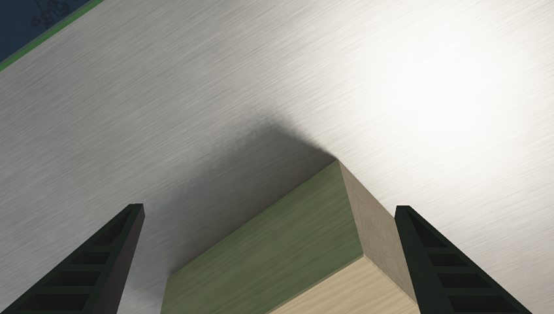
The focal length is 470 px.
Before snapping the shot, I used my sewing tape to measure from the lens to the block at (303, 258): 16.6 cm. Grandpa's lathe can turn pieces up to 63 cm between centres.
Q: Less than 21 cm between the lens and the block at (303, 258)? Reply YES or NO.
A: YES.
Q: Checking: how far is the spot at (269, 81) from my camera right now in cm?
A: Approximately 17.4 cm.
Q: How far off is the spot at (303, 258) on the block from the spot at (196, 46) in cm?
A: Approximately 8.3 cm.
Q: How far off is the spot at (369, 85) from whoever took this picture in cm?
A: Approximately 17.6 cm.
